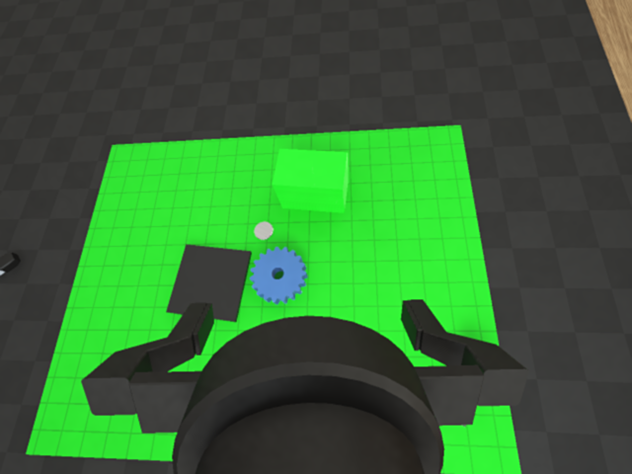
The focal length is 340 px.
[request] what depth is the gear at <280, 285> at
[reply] roughly 0.324m
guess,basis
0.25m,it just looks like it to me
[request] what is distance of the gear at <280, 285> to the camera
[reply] roughly 0.324m
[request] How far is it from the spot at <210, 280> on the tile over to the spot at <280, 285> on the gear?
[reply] roughly 0.075m
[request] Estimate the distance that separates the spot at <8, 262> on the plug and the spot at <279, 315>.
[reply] roughly 0.309m
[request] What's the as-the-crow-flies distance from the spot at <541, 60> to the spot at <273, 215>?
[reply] roughly 0.372m
